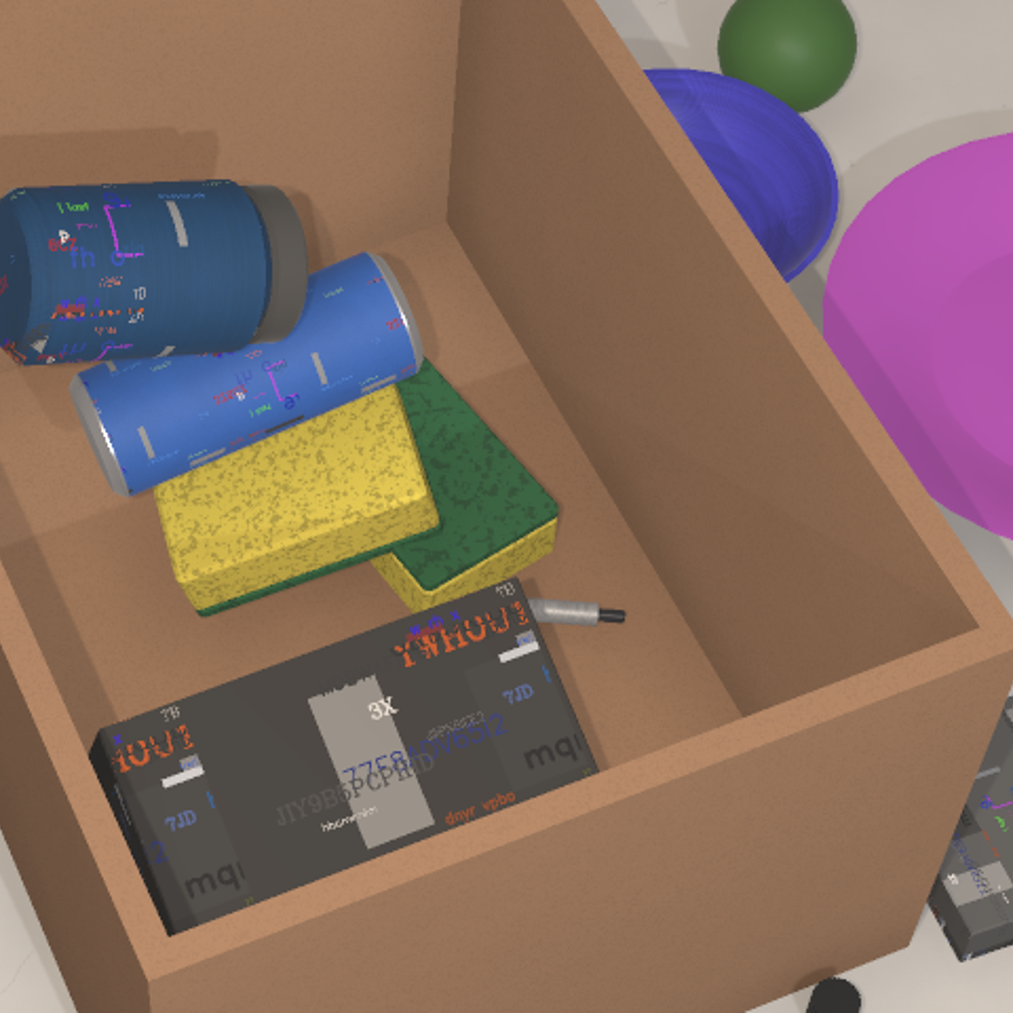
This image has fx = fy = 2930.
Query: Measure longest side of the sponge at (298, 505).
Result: Approximately 10.7cm
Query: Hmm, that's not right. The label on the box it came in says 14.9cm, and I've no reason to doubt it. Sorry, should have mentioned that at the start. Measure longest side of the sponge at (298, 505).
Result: 14.9cm
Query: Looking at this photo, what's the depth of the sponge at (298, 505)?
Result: Approximately 162.3cm
